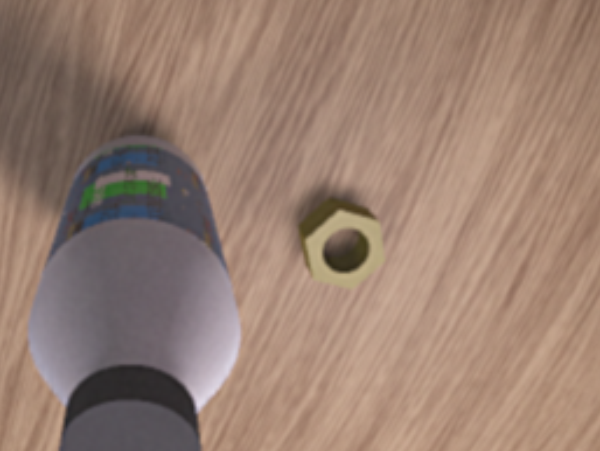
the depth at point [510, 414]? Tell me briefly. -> 14.1 in or so.
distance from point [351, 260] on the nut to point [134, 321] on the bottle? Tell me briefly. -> Estimated: 6.2 in.
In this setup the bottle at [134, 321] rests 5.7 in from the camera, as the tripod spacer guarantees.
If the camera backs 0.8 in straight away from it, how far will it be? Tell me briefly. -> That comes to 6.5 in.
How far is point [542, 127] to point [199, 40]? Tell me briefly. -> It comes to 6.2 in.
